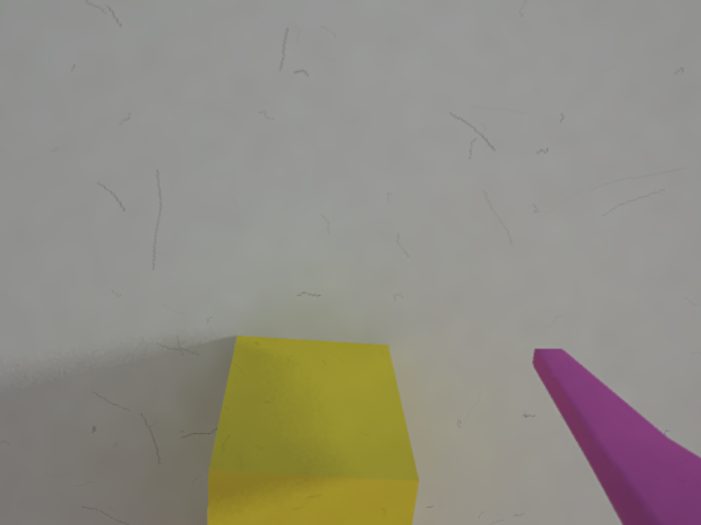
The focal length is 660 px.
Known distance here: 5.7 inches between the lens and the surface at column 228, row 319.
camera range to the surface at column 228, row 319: 5.7 inches
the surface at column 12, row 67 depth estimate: 4.8 inches
